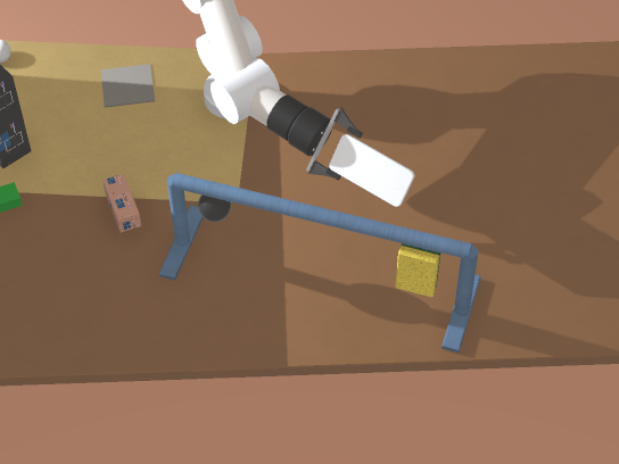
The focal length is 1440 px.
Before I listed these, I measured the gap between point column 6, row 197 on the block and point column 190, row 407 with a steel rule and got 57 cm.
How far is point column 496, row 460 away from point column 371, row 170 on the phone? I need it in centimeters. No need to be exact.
Roughly 67 cm
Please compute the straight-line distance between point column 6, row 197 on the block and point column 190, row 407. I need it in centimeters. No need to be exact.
57 cm
